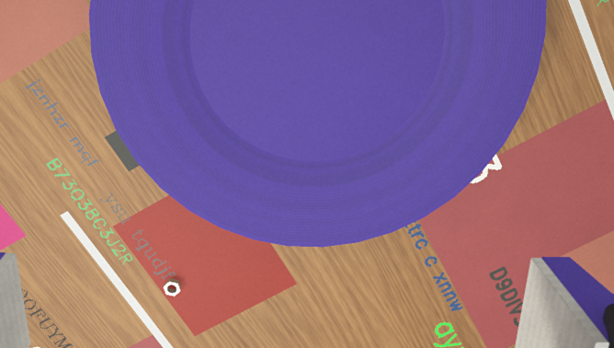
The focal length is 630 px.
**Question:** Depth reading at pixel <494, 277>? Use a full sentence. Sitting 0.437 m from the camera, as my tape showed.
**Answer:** Along the camera's viewing axis, pixel <494, 277> is 0.437 m out.

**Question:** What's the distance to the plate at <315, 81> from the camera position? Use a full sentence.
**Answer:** The plate at <315, 81> is at a depth of 0.373 m.

